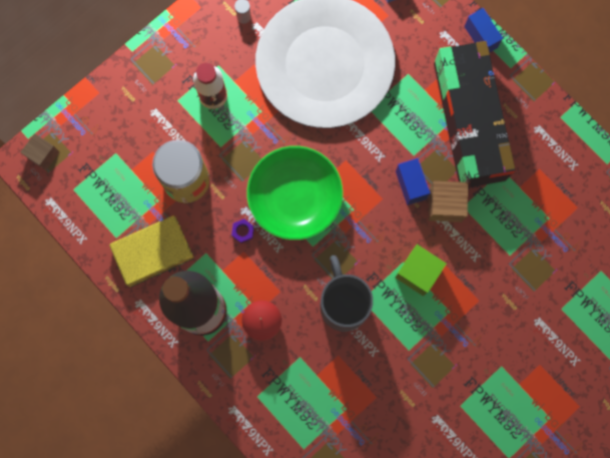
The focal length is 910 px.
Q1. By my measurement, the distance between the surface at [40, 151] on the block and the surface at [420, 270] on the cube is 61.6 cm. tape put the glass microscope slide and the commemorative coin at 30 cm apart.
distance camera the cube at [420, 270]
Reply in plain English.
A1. The depth is 137.2 cm.

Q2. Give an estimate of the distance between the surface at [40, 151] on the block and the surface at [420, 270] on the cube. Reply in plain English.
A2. Using the given value, 61.6 cm.

